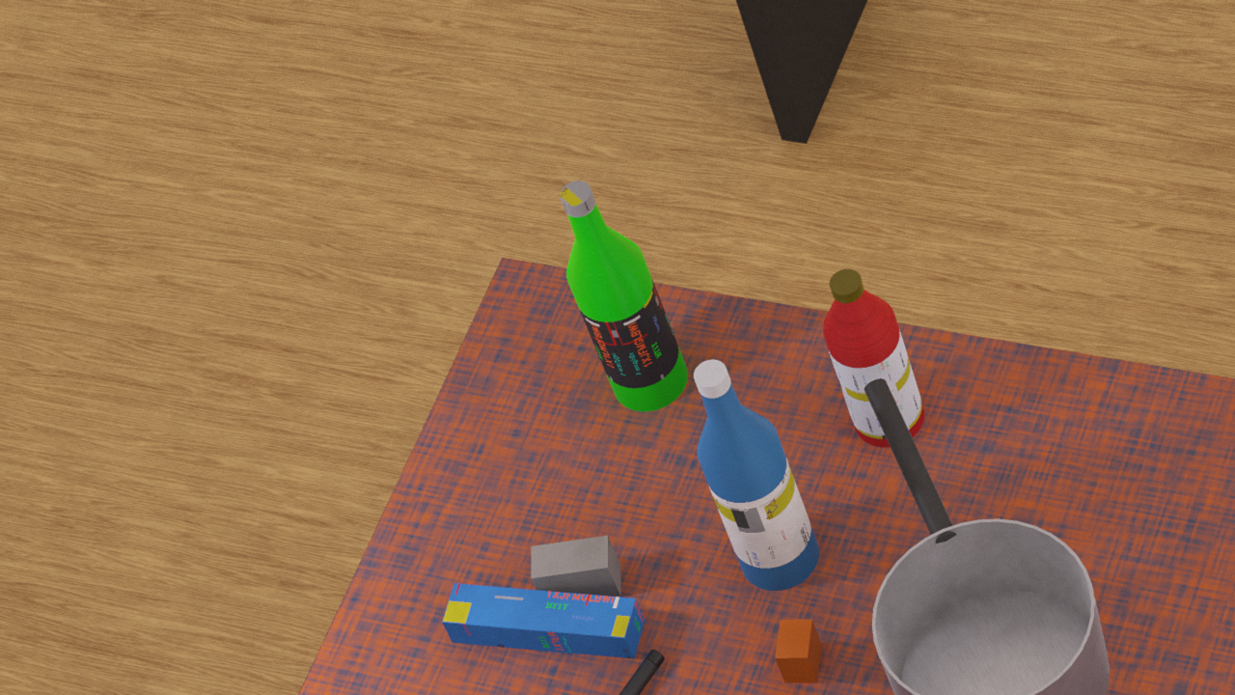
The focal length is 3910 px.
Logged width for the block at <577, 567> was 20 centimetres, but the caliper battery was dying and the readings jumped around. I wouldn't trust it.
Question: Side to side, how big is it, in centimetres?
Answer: 5 cm

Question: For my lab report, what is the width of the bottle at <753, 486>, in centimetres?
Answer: 7 cm

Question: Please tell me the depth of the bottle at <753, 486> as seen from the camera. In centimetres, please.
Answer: 355 cm

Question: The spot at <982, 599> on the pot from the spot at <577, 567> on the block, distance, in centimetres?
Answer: 38 cm

